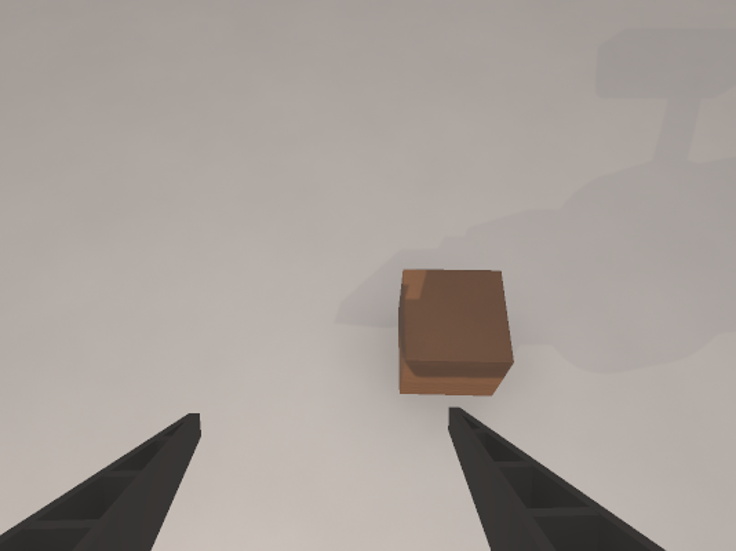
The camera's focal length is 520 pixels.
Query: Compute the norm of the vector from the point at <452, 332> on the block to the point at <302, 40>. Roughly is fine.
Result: 0.28 metres
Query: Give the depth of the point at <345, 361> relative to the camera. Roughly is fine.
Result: 0.26 metres
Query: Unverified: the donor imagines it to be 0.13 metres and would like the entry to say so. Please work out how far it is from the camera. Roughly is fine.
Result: 0.26 metres
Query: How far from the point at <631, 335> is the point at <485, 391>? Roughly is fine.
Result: 0.08 metres
